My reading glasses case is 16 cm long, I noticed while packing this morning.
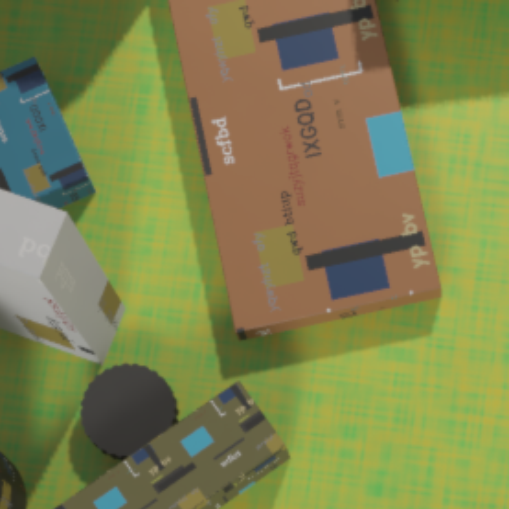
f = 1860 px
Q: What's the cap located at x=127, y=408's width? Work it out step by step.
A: Distance from the camera ≈ 105.5 cm
Endpoints: (86, 434), (164, 379)
Apparent size = √((164 − 86)² + (434 − 379)²) = 95 px
True size = distance from the camera × apparent size ÷ focal length = 105.5 × 95 ÷ 1860 = 5.4 cm
